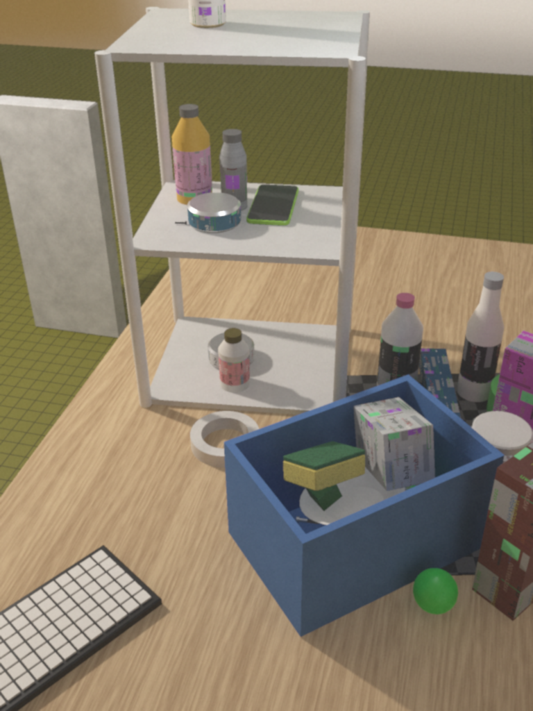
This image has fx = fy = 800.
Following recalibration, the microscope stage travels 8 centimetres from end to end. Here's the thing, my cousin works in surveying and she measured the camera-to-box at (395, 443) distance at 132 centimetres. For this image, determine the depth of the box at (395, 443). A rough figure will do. 132 centimetres
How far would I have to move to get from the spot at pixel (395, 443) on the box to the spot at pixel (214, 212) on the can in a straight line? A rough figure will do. 60 centimetres
